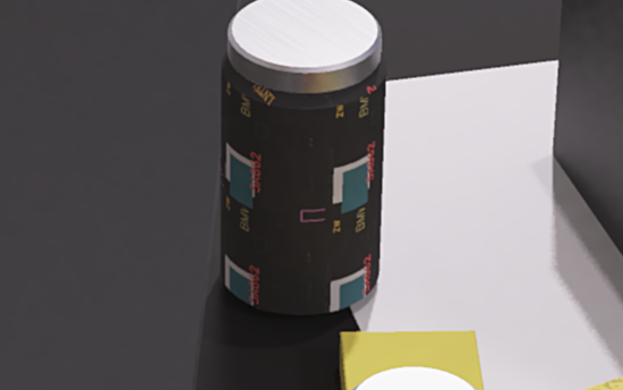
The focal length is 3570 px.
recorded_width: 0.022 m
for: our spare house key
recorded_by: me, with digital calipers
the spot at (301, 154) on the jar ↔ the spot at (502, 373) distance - 0.14 m
